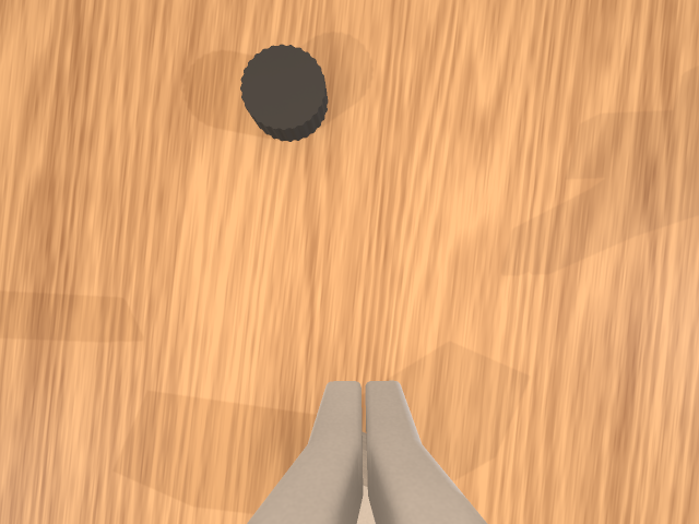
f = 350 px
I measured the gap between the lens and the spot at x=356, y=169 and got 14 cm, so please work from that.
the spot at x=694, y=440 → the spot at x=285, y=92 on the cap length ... 20.7 cm
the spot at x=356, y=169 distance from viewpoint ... 14 cm
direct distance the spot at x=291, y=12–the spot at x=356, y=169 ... 6.8 cm
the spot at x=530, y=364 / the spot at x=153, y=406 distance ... 15.1 cm
